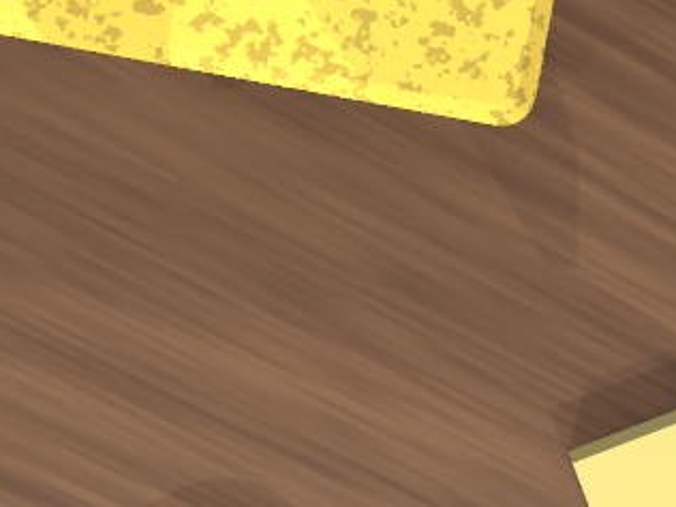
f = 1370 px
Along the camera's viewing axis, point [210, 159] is 171 mm out.
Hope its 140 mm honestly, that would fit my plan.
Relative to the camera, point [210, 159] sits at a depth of 171 mm.
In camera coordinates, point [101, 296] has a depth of 174 mm.
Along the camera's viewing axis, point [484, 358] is 172 mm out.
